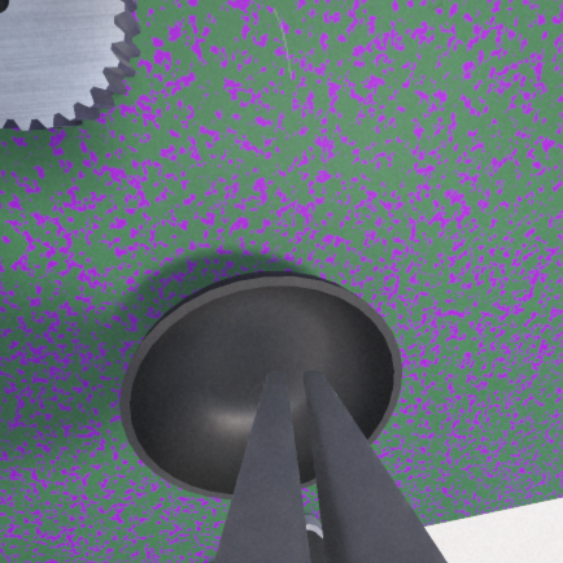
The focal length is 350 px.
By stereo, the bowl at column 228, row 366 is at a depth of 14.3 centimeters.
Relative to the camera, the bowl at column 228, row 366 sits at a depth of 14.3 centimeters.
